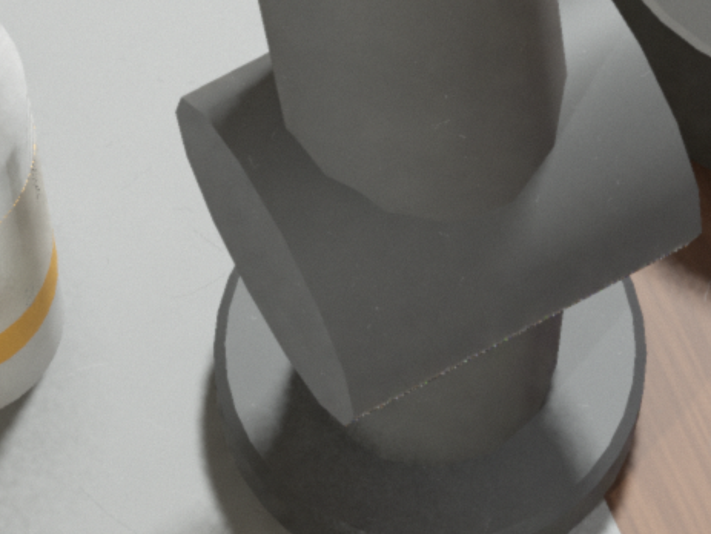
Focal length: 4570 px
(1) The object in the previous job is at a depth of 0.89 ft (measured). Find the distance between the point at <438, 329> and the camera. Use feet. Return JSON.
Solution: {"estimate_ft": 4.3}
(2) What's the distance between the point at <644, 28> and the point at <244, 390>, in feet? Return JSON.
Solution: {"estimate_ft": 0.6}
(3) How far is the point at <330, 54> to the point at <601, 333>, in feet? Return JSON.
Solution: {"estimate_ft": 0.9}
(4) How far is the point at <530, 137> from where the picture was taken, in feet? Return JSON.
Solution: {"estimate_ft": 4.2}
